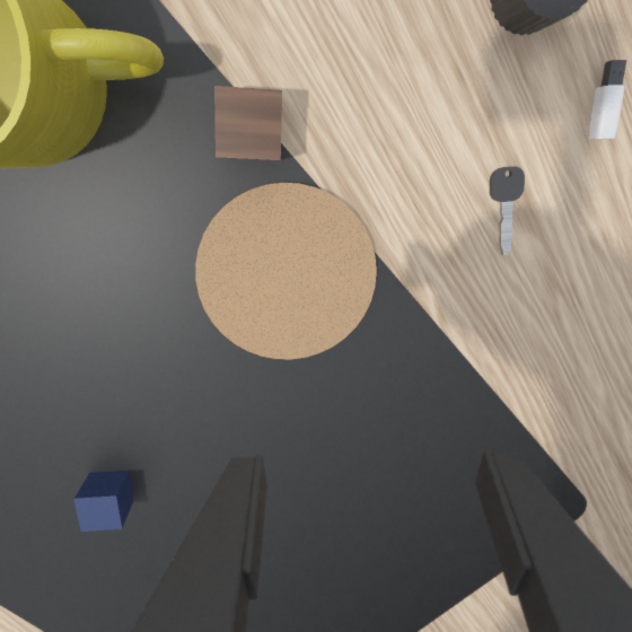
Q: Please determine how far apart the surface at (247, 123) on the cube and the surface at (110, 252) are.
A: 10.6 cm
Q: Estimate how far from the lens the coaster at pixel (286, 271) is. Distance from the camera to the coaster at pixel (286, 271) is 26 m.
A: About 26.4 cm, going by the photo. Is 26 m a typo?
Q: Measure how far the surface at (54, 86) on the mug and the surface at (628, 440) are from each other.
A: 39.2 cm
